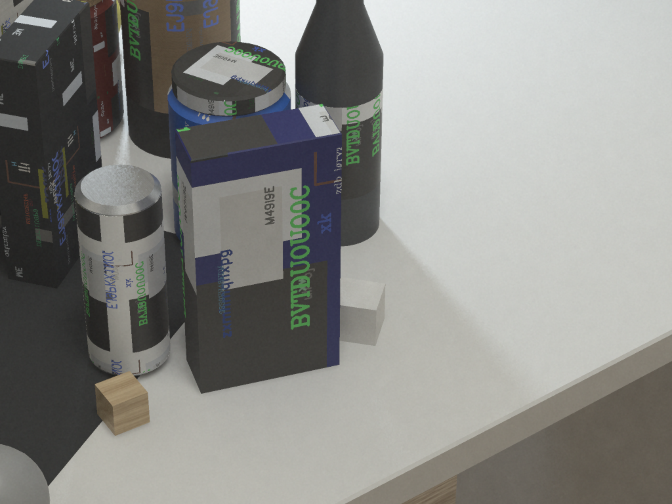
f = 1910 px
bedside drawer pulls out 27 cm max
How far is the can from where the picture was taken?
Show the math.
Physical size ≈ 13.5 cm
Edges: (116, 164), (128, 371)
Size in the image = √((128 - 116)² + (371 - 164)²) = 207 px
Distance from the camera = focal length × physical size / size in the image = 1910 × 13.5 / 207 = 124.6 cm
